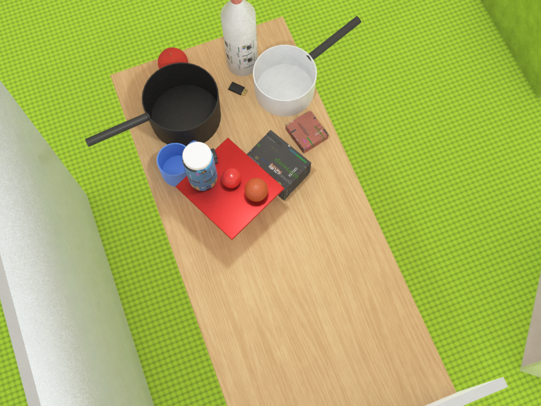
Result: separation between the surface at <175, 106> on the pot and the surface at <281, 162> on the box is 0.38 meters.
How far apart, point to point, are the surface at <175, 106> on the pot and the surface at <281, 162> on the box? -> 0.38 meters
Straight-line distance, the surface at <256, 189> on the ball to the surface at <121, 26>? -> 1.63 meters
